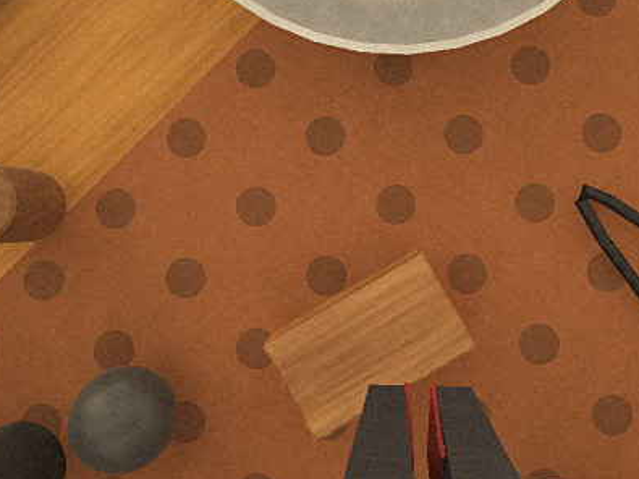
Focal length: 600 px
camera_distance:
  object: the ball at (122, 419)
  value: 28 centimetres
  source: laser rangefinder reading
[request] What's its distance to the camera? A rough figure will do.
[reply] 28 centimetres.
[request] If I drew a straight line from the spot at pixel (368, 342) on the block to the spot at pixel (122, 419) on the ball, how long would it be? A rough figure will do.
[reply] 11 centimetres.
